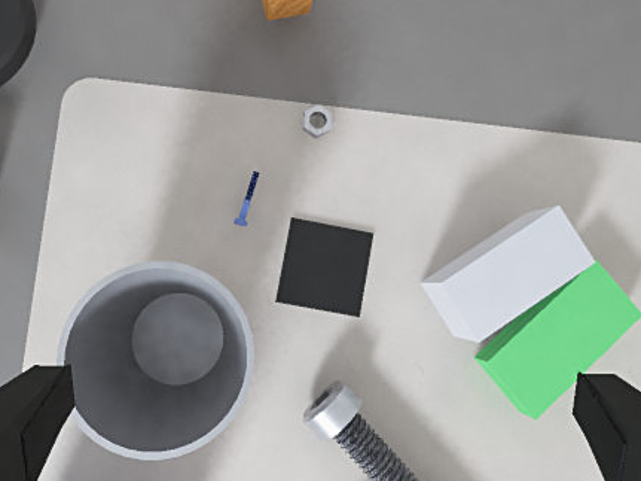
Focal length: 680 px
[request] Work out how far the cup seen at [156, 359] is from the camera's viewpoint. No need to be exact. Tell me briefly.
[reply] The distance from the camera to the cup seen at [156, 359] is 38 cm.
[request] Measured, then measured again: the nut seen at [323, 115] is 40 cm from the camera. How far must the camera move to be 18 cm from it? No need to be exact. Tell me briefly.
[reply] Going by the figure you gave, it's 22 cm.
